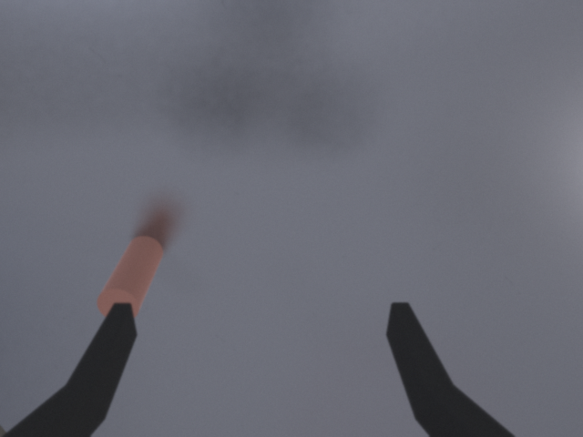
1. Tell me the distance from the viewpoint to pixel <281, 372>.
Approximately 10.3 inches.
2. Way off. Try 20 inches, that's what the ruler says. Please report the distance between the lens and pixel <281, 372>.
20 inches.
